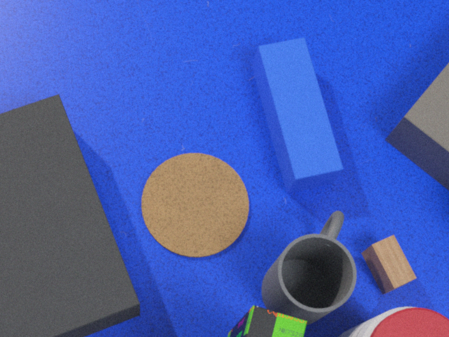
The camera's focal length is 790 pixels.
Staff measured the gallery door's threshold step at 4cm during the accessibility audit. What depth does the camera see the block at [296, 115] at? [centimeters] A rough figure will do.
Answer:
73
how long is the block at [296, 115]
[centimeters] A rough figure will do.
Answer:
14
